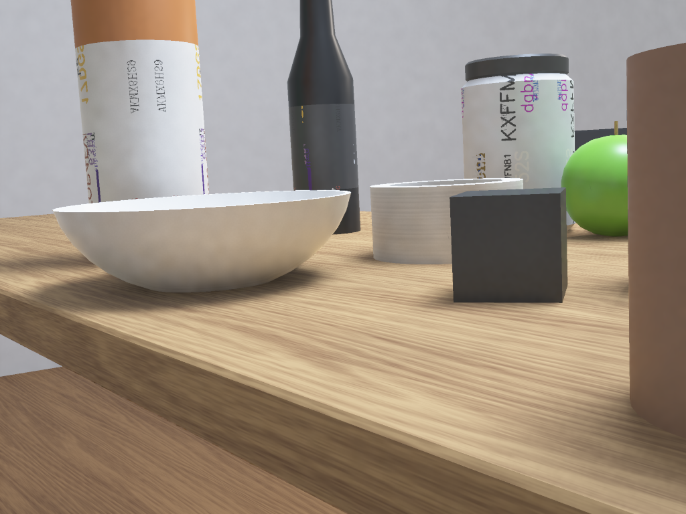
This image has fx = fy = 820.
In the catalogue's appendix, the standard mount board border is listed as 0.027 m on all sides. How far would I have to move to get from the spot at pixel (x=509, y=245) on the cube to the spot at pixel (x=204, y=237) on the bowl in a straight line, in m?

0.146 m

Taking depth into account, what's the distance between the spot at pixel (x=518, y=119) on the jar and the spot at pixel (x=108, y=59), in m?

0.302 m

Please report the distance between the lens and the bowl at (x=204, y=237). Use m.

0.403 m

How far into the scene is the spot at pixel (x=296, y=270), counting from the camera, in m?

0.512 m

